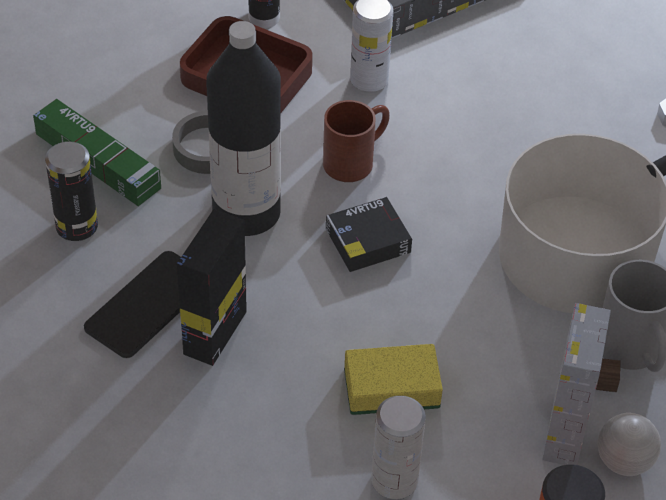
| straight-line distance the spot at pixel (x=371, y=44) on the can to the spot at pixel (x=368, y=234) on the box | 0.29 meters |
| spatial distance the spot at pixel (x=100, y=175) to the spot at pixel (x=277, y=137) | 0.28 meters |
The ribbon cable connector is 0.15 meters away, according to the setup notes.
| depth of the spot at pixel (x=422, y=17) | 2.38 meters |
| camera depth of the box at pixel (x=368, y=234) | 2.1 meters |
